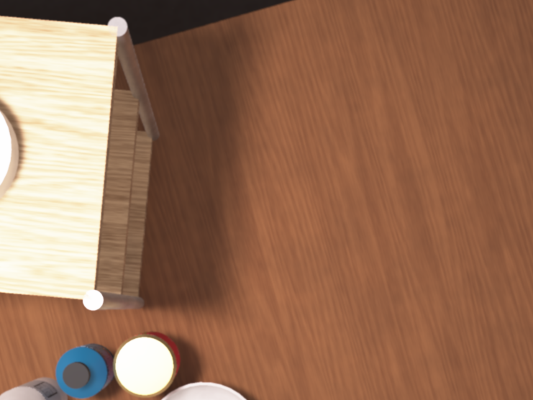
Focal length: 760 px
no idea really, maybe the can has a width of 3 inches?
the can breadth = 2.8 inches
